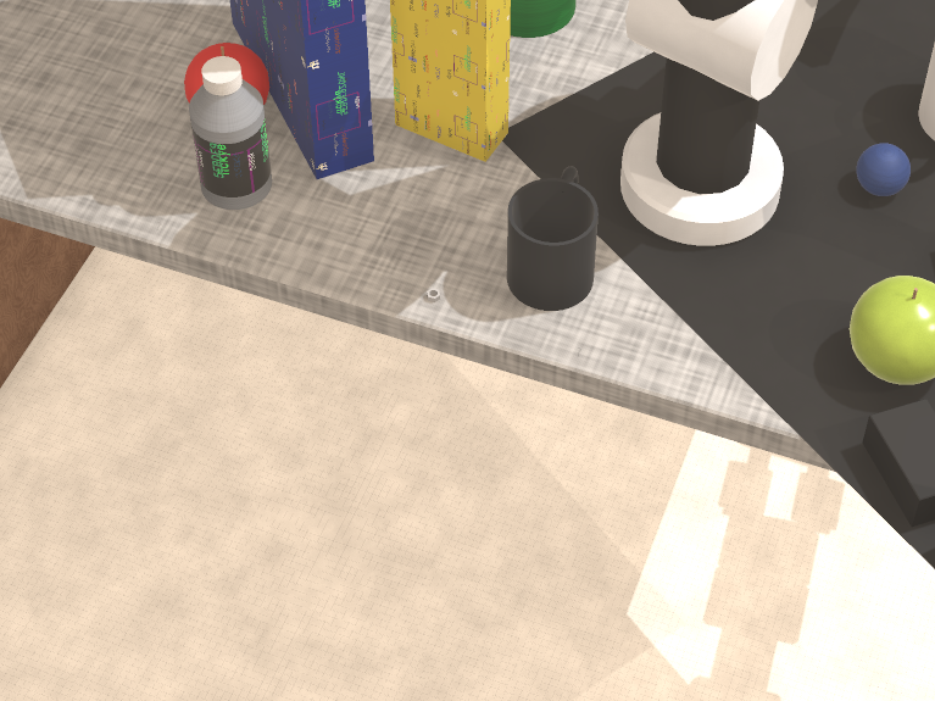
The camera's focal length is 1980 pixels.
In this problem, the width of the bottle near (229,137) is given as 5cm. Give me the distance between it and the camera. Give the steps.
Real size = 5.0 cm (from the question)
Opposite edges: (193, 138), (265, 127)
Size in pixels = sqrt((265 - 193)^2 + (138 - 127)^2) = 73 px
Distance = focal length * real size / size in pixels = 1980 * 5.0 / 73 = 135.6 cm
